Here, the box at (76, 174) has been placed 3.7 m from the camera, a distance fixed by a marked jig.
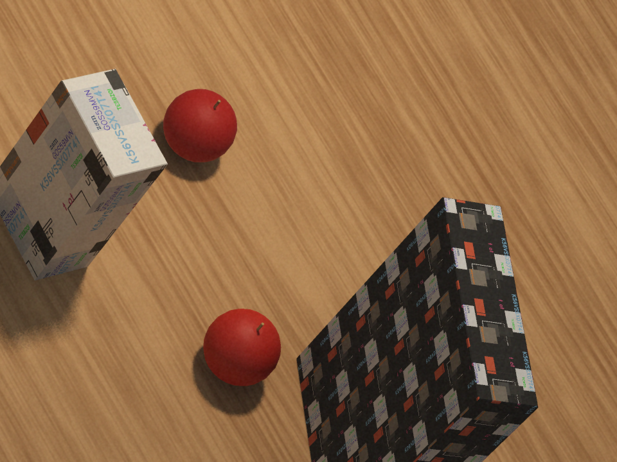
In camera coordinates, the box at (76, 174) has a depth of 3.7 m.
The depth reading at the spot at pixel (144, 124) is 3.7 m.
